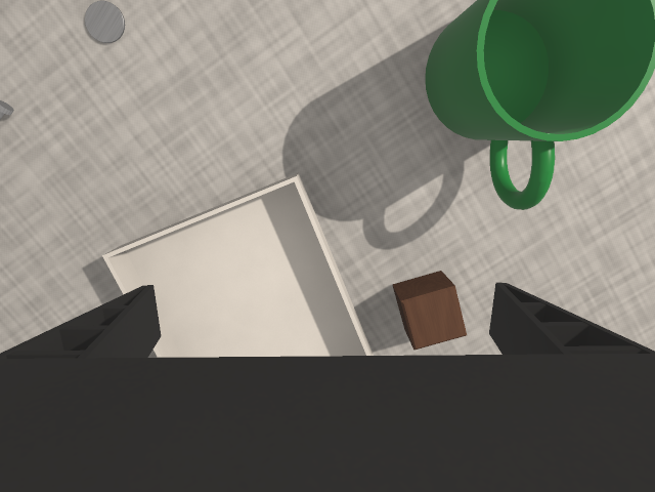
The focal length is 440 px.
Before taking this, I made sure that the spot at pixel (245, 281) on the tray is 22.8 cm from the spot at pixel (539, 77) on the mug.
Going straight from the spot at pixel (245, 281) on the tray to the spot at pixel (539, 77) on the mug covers 22.8 cm.
